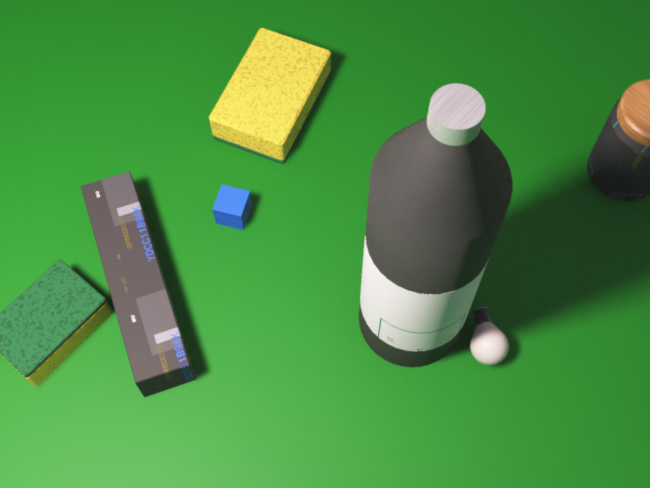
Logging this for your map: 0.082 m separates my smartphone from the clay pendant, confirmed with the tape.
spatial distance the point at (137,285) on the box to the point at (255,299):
0.102 m
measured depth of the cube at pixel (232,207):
0.776 m
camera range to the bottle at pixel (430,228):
0.525 m
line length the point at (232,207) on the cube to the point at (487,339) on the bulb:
0.246 m
